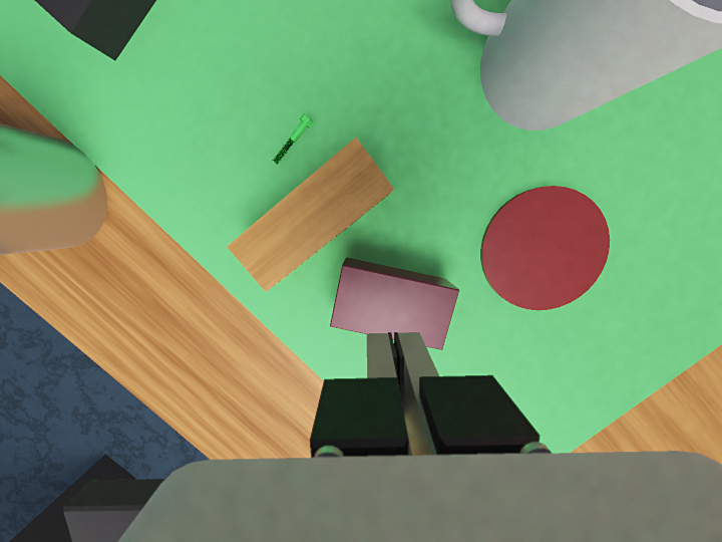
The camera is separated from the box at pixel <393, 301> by 0.182 m.
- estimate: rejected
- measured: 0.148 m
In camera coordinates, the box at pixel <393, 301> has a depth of 0.148 m.
